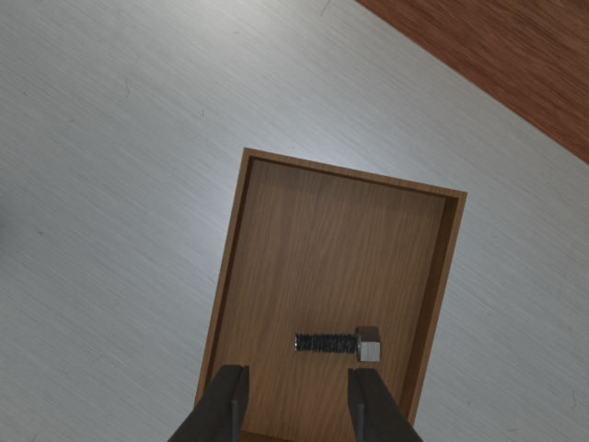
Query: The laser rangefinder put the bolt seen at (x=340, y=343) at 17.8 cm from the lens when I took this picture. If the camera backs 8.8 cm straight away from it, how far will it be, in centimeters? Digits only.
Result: 26.6
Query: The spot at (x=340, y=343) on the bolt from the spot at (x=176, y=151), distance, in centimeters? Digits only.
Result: 15.1
